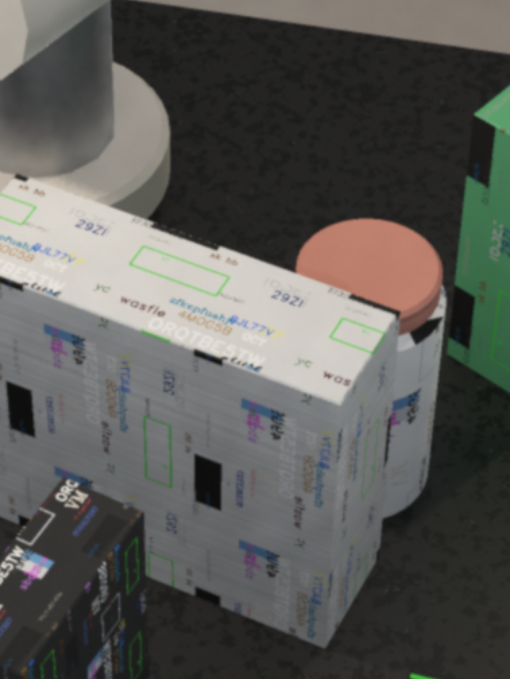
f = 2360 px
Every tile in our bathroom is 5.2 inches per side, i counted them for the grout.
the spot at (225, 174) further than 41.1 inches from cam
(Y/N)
Y.
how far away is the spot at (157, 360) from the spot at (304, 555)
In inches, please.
Approximately 4.6 inches.
